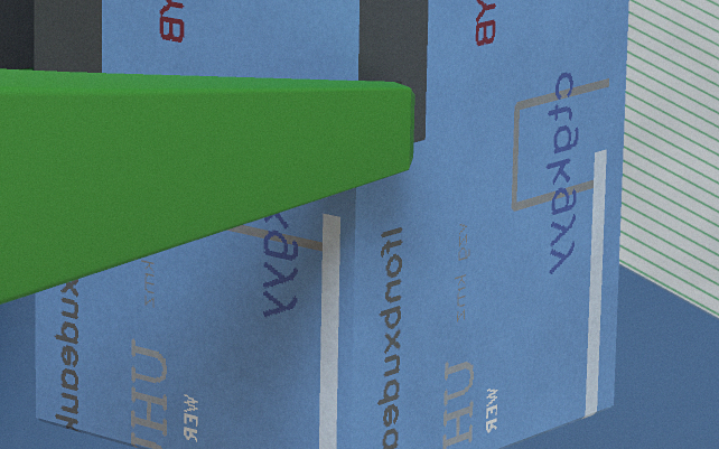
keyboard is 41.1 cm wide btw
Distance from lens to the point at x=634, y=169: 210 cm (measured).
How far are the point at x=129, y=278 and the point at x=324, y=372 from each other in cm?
Straight line: 4.1 cm.

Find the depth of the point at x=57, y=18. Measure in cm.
The camera is 56.4 cm from the point at x=57, y=18.

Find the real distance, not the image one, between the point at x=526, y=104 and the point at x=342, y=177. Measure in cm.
It comes to 5.3 cm.

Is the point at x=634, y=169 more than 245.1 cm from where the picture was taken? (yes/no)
no

